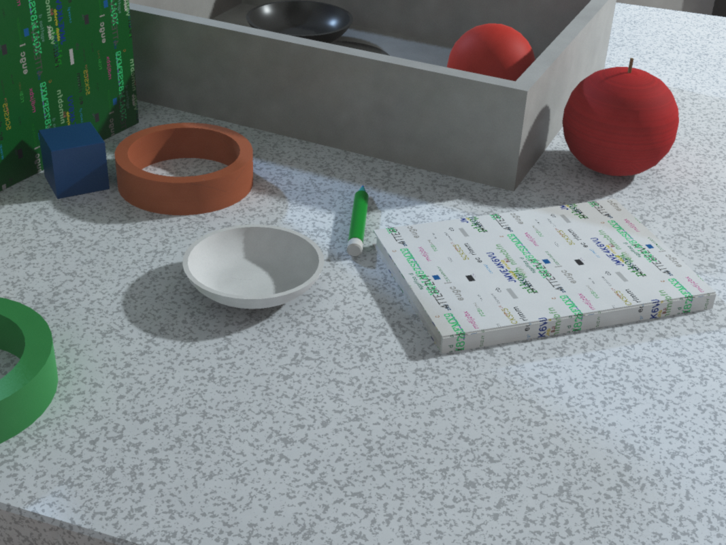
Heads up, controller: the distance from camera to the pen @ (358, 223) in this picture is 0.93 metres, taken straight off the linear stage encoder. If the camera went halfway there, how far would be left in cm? 46.5 centimetres
